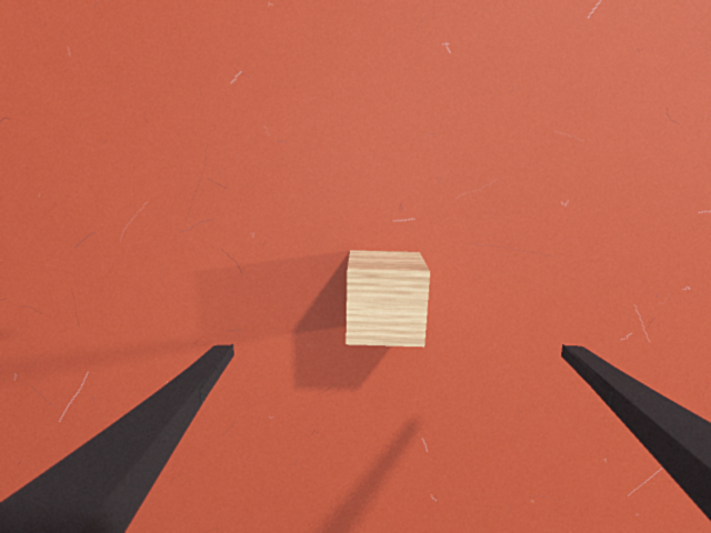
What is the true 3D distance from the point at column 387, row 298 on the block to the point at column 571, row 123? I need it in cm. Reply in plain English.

About 10.2 centimeters, straight-line.

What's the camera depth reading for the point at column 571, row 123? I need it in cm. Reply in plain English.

Maybe 16.7 centimeters.

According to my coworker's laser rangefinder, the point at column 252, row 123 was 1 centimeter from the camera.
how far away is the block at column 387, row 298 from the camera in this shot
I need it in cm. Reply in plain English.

Maybe 15.6 centimeters.

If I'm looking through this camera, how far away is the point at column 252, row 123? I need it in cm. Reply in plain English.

About 16.9 centimeters, going by the photo. Is 1 centimeter a typo?

